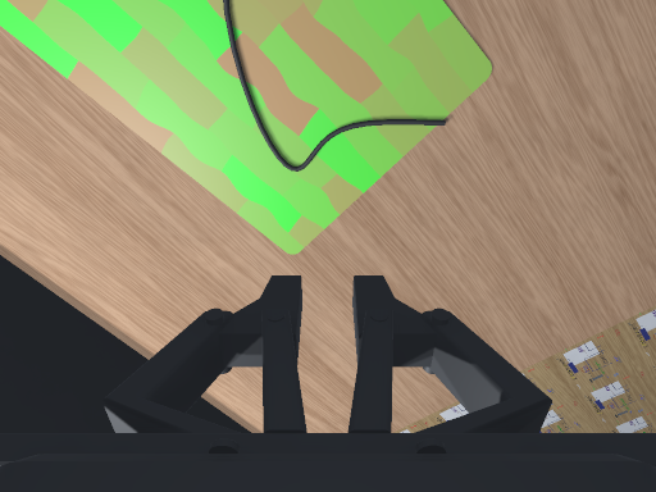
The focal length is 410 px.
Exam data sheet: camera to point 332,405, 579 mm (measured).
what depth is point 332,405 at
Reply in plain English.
From what you told me, 579 mm.

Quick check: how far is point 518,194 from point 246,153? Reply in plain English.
I get 276 mm.

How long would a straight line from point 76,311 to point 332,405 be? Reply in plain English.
It comes to 399 mm.

